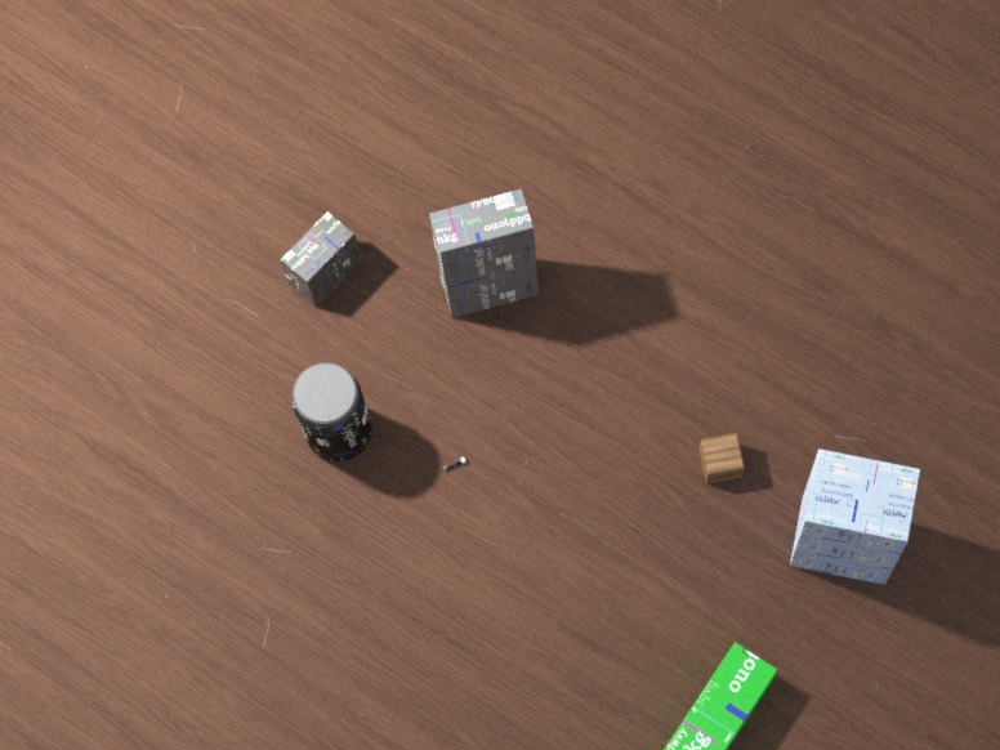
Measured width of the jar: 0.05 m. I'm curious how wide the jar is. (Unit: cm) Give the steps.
True span ≈ 5.0 cm (given)
There's nothing to calculate: the width is 5.0 cm.
